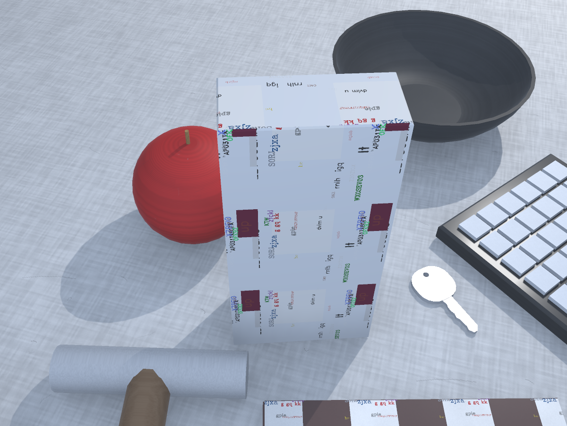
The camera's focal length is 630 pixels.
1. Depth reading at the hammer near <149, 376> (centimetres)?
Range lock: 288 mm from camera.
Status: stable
28.8
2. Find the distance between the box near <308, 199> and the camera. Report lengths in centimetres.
24.8
